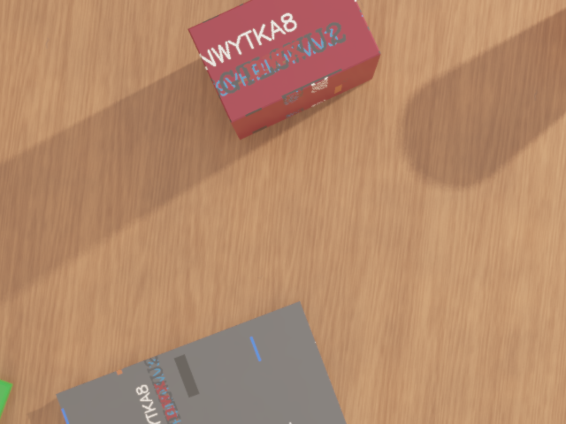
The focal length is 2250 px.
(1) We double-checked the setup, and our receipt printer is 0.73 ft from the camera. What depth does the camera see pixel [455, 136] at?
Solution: 4.9 ft
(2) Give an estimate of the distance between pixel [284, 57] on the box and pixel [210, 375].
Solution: 0.9 ft
